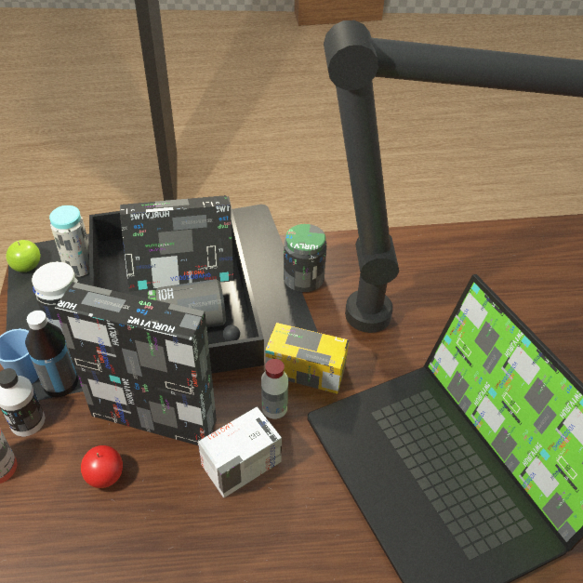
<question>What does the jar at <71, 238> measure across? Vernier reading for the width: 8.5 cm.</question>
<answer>8.5 cm.</answer>
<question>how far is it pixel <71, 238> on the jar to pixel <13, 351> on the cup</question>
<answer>34 cm.</answer>
